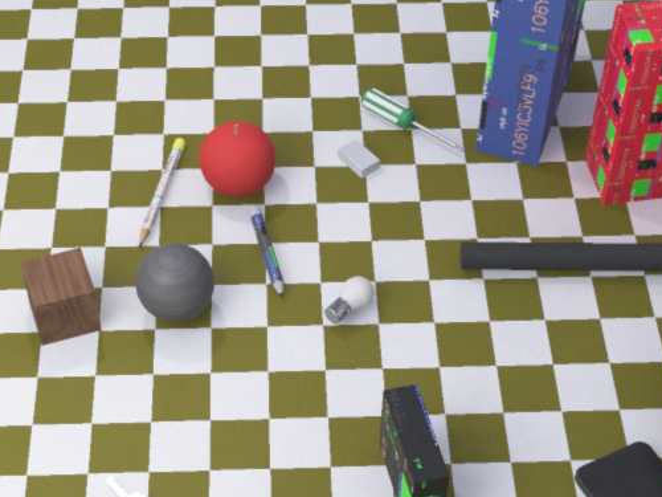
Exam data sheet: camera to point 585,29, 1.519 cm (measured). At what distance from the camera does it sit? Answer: Roughly 1.519 meters. The 1.519 cm figure must have the wrong number or unit.
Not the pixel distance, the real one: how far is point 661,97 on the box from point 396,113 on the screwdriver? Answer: About 0.264 meters apart.
